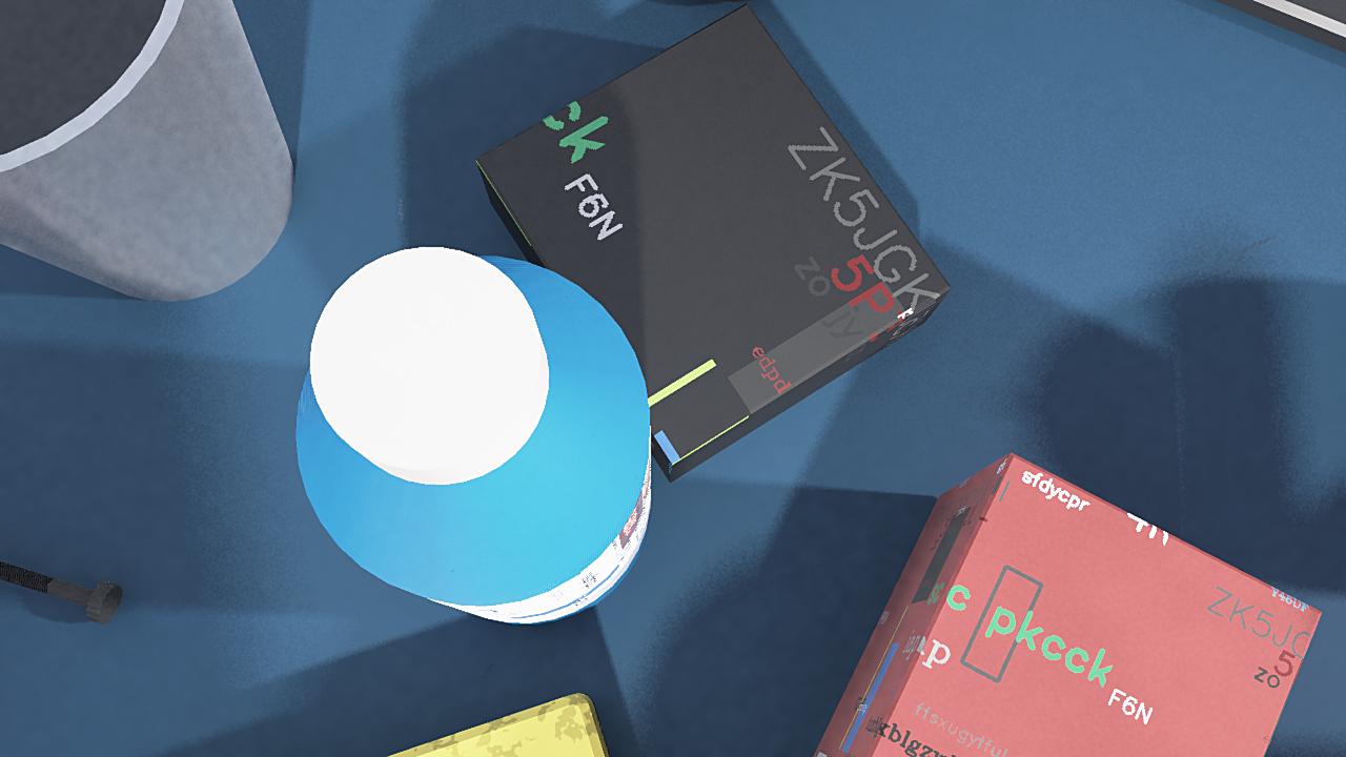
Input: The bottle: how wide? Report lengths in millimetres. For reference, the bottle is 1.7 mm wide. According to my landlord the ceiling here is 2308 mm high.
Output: Roughly 58 mm. The 1.7 mm figure must have the wrong number or unit.
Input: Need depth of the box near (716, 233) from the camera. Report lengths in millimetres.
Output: About 287 mm.
